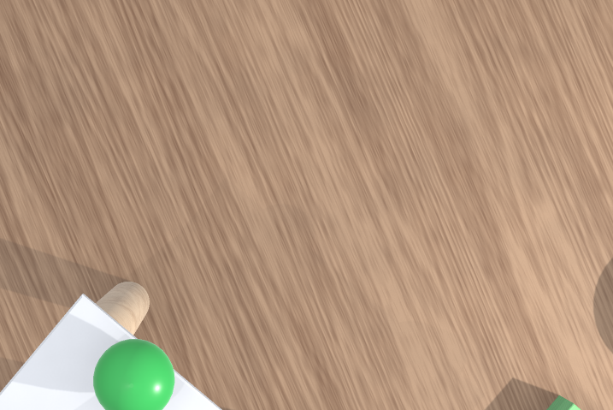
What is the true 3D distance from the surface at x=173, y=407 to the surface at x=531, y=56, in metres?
0.427
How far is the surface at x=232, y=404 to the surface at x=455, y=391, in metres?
0.155
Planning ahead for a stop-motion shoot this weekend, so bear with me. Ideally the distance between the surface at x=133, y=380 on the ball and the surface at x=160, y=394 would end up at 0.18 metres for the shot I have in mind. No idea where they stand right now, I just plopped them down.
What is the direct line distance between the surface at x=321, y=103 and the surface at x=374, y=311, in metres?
0.149
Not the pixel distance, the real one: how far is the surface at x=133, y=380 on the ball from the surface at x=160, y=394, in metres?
0.015
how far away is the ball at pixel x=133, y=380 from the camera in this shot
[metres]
0.599
